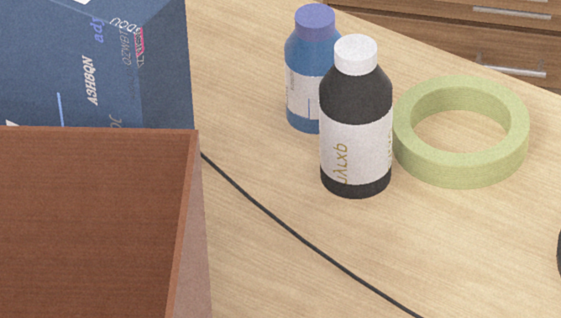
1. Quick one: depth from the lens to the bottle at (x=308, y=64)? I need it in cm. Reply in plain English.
The camera sees the bottle at (x=308, y=64) at a depth of 139.6 cm.
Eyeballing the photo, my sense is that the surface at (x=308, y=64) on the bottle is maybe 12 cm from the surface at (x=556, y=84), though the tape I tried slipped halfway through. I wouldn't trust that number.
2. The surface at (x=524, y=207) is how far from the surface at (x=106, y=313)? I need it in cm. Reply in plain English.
Straight-line distance, the surface at (x=106, y=313) to the surface at (x=524, y=207): 33.4 cm.
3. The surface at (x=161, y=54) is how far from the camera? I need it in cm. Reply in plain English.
The z-distance from the camera to the surface at (x=161, y=54) is 111.6 cm.
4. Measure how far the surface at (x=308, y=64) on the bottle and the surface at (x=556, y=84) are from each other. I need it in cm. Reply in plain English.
Taking depth into account, the surface at (x=308, y=64) on the bottle and the surface at (x=556, y=84) are 152.3 cm apart.
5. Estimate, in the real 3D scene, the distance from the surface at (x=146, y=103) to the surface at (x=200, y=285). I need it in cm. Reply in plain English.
Taking depth into account, the surface at (x=146, y=103) and the surface at (x=200, y=285) are 11.6 cm apart.
